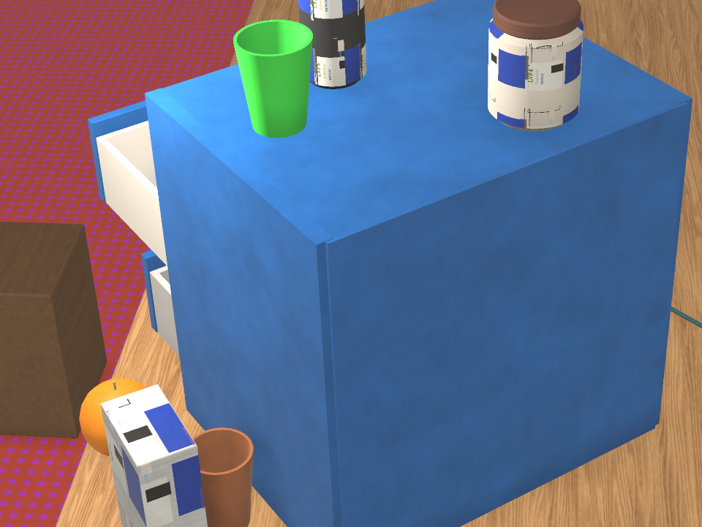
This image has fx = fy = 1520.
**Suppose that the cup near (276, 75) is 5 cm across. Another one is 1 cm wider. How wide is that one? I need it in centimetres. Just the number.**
6

